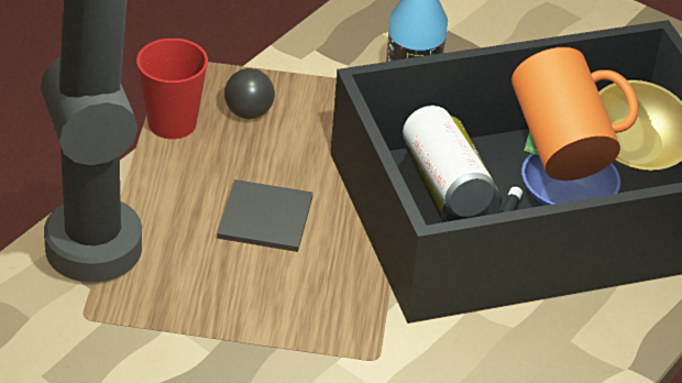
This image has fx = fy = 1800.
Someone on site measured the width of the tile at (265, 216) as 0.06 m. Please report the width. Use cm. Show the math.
Physical size ≈ 6.0 cm (given)
No estimate is needed, so the answer is 6.0 cm.
